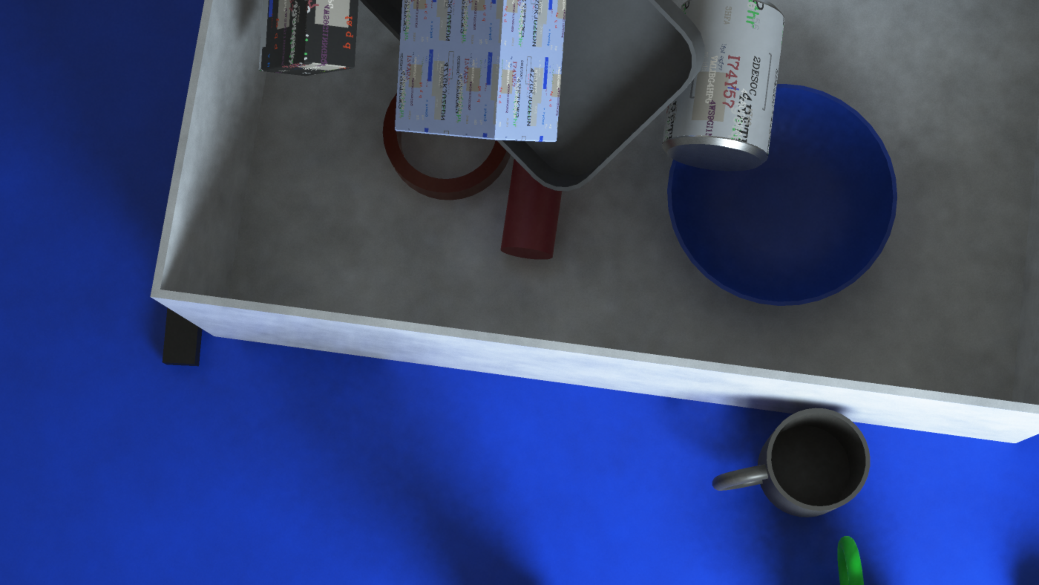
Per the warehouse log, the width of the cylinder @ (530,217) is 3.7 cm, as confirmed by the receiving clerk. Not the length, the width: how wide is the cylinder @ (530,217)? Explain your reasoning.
Physical size ≈ 3.7 cm (your figure)
Answer: 3.7 cm
